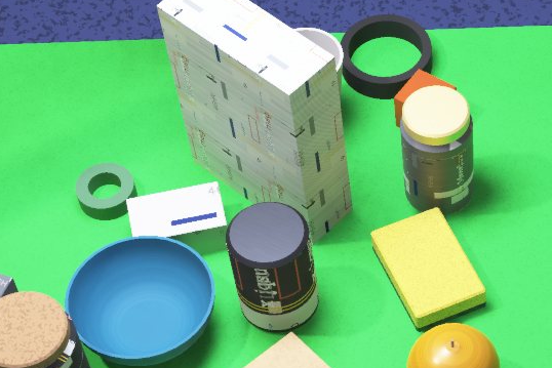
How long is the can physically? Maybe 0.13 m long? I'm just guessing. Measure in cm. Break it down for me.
Depth ≈ 155.4 cm
Opposite edges: (261, 202), (283, 331)
Size in pixels = sqrt((283 - 261)^2 + (331 - 202)^2) = 131 px
Focal length ≈ 1710 px
True size = depth * size in pixels / focal length = 155.4 * 131 / 1710 = 11.9 cm
